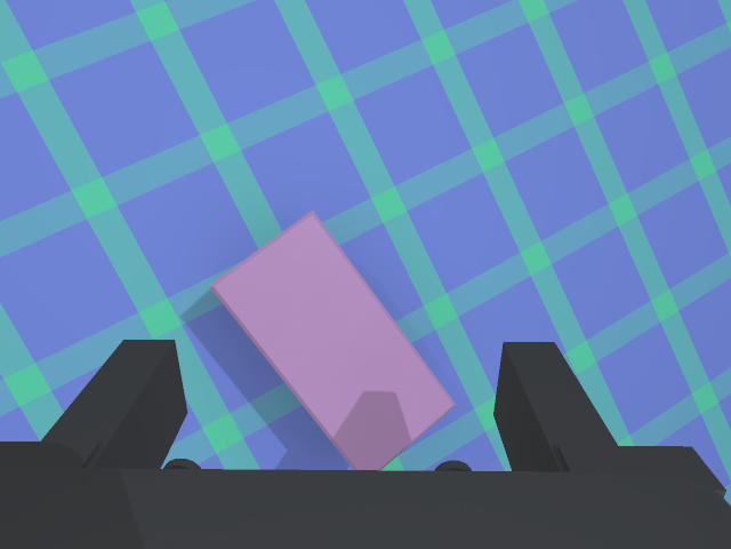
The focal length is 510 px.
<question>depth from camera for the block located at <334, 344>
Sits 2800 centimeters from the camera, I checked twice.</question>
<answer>It looks closer to 15 centimeters, so I'd double-check that 2800 centimeters.</answer>
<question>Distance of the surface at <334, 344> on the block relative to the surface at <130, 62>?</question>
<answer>About 11 centimeters.</answer>
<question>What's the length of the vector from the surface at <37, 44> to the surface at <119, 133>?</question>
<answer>About 4 centimeters.</answer>
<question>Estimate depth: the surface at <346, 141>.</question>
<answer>About 18 centimeters.</answer>
